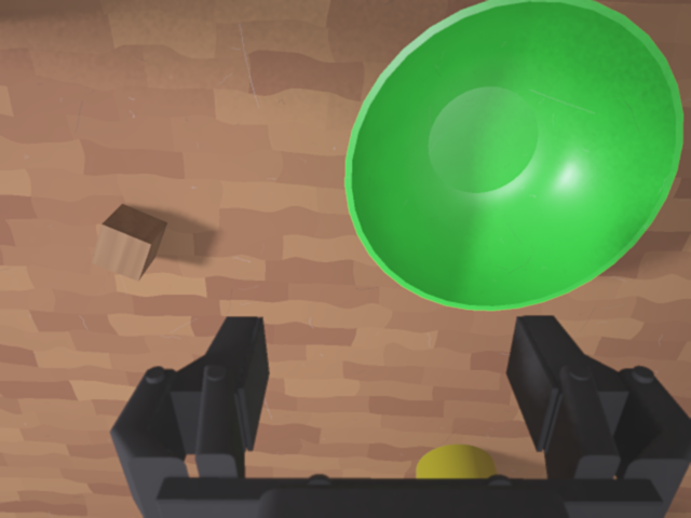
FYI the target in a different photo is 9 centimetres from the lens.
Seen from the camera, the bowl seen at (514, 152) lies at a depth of 28.2 centimetres.
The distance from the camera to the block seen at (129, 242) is 28.9 centimetres.
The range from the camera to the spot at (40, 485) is 45.5 centimetres.
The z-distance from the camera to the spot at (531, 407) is 13.1 centimetres.
